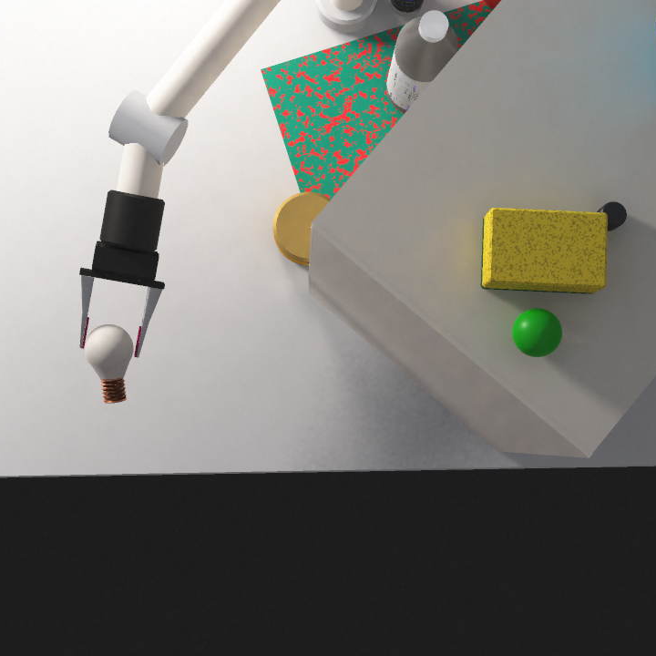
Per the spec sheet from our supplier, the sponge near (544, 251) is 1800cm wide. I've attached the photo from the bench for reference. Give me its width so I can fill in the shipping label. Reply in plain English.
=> About 6.5cm, going by the photo. Is 1800cm a typo?
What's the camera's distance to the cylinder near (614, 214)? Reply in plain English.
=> Approximately 93.4cm.
